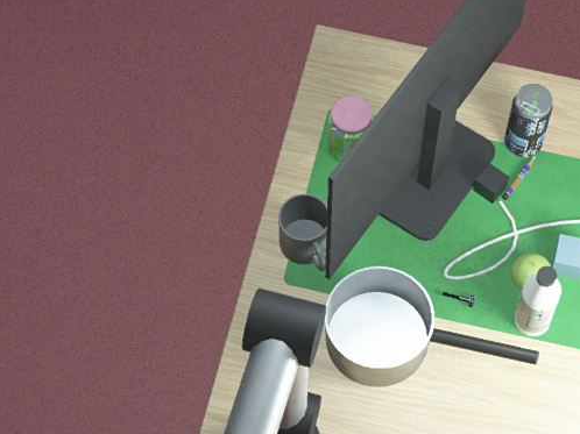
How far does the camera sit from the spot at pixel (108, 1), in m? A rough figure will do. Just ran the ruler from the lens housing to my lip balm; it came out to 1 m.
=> roughly 4 m
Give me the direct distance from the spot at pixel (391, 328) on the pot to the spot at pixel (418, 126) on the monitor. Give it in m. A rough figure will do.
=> roughly 0.3 m
